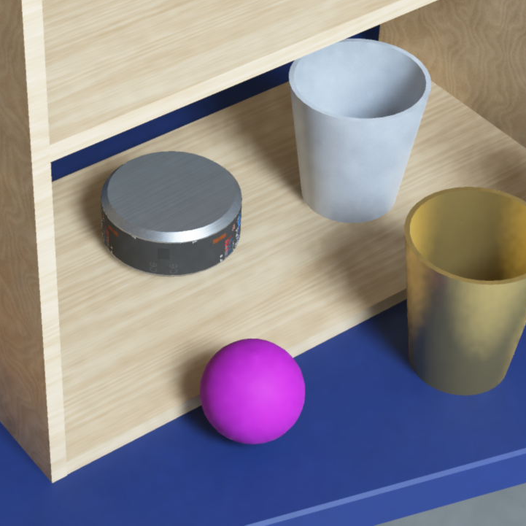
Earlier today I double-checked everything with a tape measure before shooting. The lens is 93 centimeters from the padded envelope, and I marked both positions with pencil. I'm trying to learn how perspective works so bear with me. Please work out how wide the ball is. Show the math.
Distance from the camera: about 88.1 cm
Edges: (200, 391), (304, 391)
Apparent size = 304 - 200 = 104 px
Focal length: about 1660 px
True size = distance from the camera * apparent size / focal length = 88.1 * 104 / 1660 = 5.5 cm
